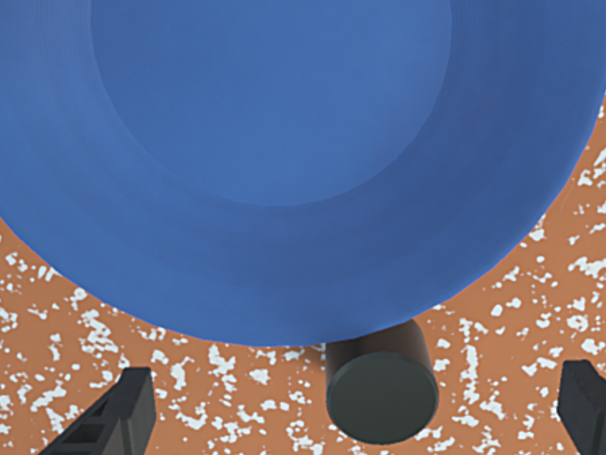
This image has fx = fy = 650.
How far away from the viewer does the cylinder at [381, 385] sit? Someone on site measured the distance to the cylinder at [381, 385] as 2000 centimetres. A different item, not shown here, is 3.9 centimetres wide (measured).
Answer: That 2000 centimetres doesn't fit this picture. I'd estimate 20.3 centimetres.
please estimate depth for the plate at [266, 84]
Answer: ~19.4 centimetres
